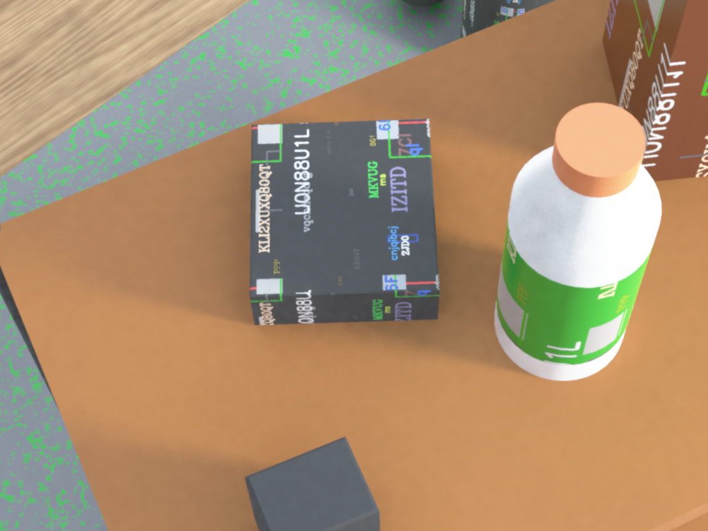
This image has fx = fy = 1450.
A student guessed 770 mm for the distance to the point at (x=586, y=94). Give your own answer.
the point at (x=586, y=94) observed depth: 663 mm
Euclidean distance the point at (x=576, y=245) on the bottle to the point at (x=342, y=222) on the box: 126 mm
